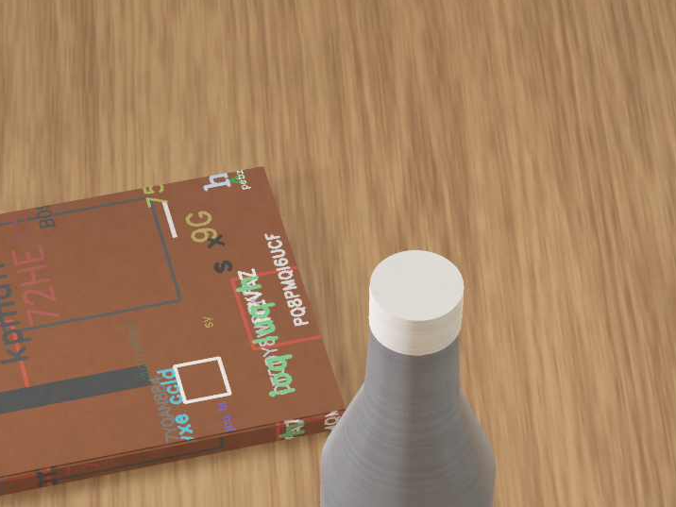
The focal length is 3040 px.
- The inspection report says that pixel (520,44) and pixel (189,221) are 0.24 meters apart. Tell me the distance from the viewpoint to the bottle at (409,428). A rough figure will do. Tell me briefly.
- Depth: 1.26 meters.
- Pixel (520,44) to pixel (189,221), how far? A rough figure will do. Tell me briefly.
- 0.24 meters
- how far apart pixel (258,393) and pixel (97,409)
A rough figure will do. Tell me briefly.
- I get 0.08 meters.
